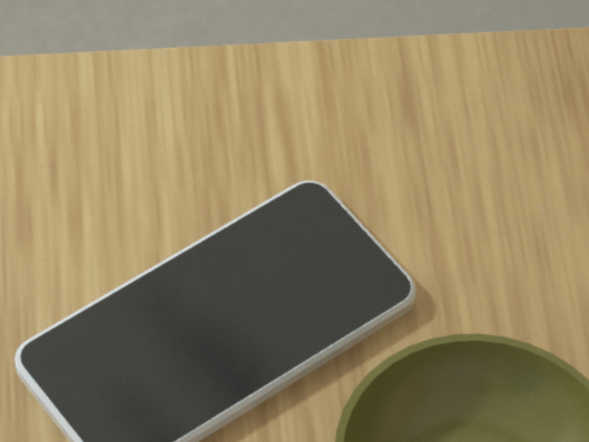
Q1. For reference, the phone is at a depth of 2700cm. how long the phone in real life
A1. about 14.3cm

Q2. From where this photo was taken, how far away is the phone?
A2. About 77.8cm, going by the photo. Is 2700cm a typo?

